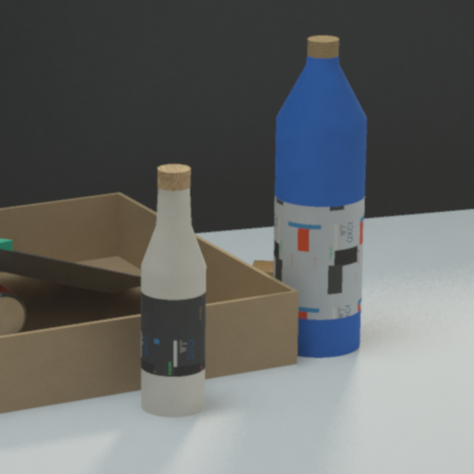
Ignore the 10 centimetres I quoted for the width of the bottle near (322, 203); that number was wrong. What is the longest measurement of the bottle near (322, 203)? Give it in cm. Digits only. 32
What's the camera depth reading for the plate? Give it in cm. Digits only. 253
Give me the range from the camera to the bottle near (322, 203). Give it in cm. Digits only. 246
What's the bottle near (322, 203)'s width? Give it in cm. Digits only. 9
